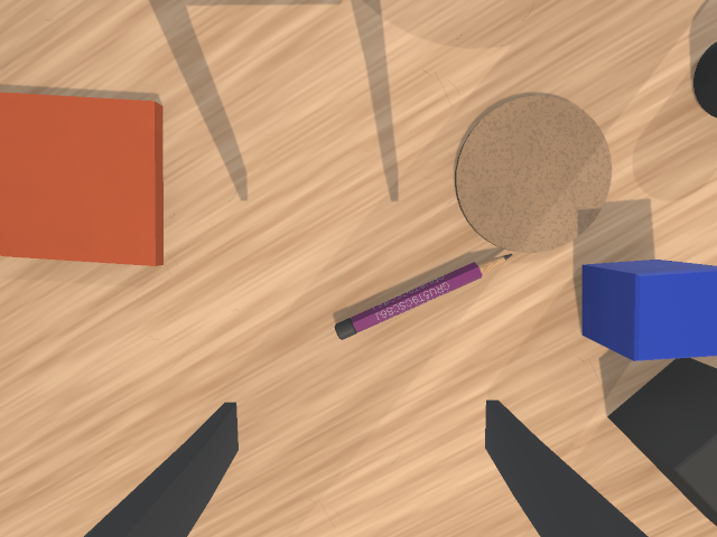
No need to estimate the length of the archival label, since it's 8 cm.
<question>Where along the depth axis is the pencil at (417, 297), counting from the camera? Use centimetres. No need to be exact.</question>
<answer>approximately 21 cm</answer>
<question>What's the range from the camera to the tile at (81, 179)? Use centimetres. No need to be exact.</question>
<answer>approximately 20 cm</answer>
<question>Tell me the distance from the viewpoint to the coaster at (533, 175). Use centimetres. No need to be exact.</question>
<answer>approximately 20 cm</answer>
